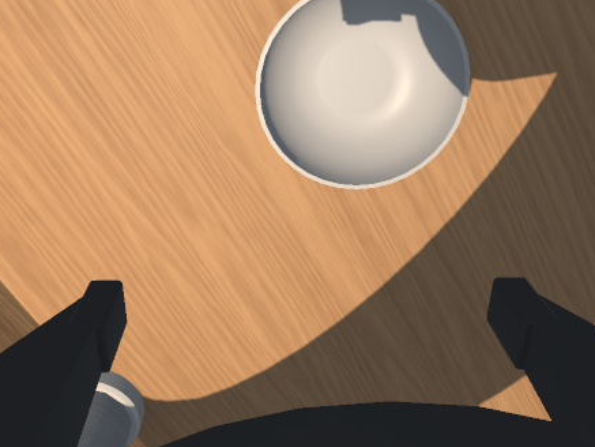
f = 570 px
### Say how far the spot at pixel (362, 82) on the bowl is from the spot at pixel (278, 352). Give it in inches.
9.7

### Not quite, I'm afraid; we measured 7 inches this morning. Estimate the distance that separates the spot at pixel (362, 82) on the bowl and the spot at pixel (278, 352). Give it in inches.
7

